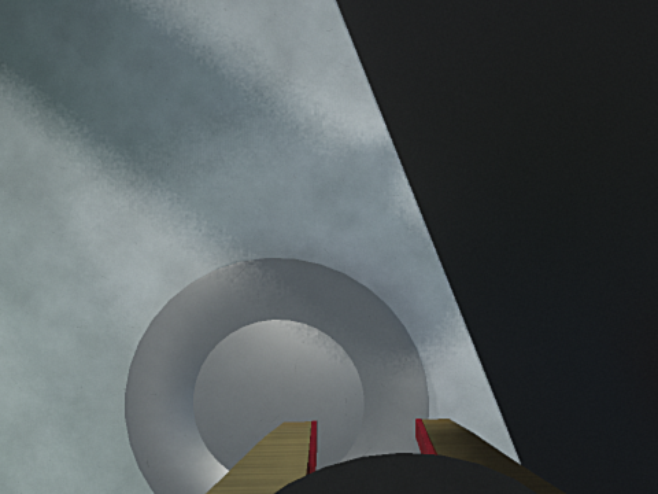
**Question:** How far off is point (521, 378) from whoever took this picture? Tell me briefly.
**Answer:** About 130.1 cm from the camera.

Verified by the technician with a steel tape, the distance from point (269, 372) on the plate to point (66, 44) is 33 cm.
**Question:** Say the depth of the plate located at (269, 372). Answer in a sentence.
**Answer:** That's 42.7 cm.

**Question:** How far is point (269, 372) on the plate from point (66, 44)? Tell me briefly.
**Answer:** 33 cm

